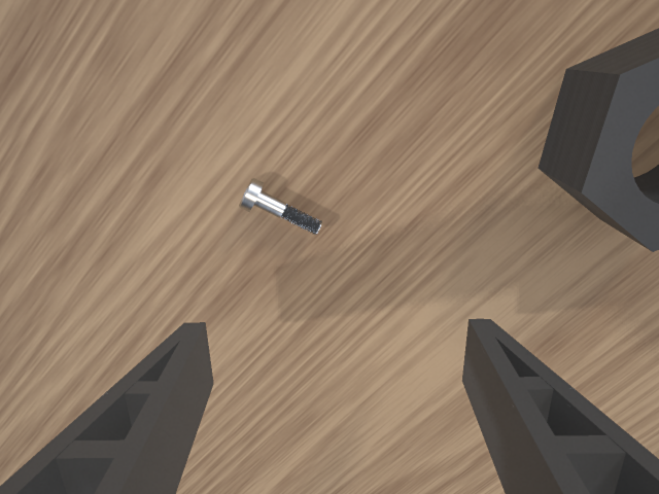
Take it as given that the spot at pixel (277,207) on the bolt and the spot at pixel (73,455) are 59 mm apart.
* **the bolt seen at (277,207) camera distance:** 104 mm
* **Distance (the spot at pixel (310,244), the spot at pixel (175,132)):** 39 mm
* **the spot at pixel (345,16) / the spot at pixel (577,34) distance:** 48 mm
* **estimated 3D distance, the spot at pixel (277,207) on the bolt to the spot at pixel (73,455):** 59 mm
